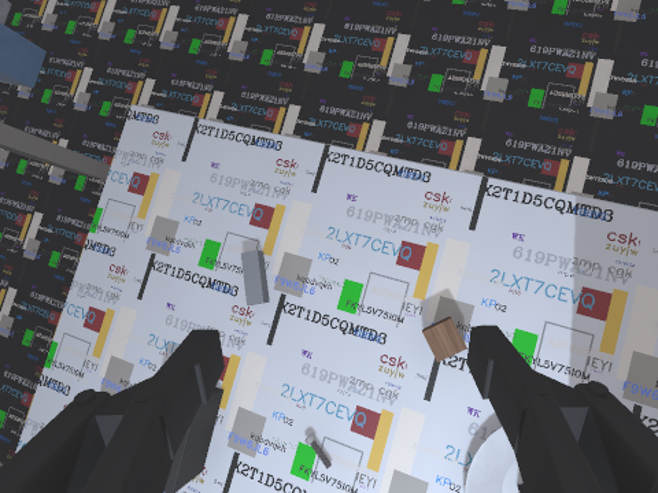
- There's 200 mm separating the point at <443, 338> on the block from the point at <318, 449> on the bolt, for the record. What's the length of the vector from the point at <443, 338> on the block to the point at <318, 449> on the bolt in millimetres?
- 200 mm, going by the figure you gave.
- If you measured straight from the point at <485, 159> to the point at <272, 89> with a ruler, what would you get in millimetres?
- I get 934 mm.
